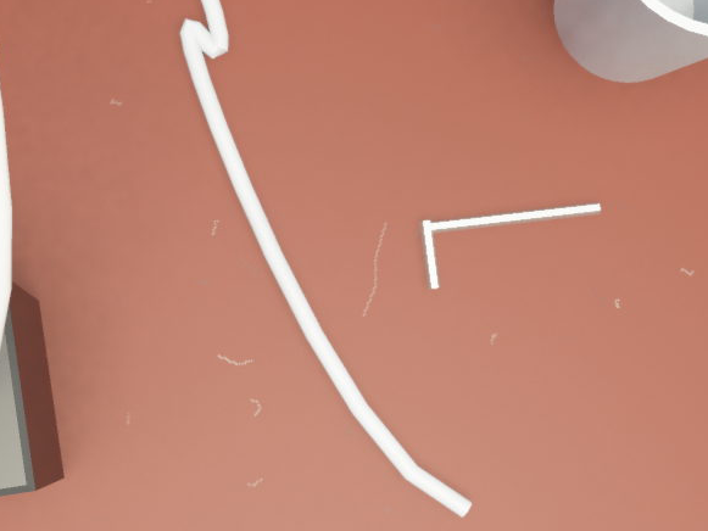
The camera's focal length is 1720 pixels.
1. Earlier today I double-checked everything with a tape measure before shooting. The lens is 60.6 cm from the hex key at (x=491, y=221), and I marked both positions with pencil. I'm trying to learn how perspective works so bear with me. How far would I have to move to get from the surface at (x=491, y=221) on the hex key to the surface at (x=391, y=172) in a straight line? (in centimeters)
around 3.9 centimetres
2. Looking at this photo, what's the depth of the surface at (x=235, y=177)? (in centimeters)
around 59.7 centimetres
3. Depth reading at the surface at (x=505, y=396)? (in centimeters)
around 60.5 centimetres
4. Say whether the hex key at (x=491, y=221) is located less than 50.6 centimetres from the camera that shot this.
no
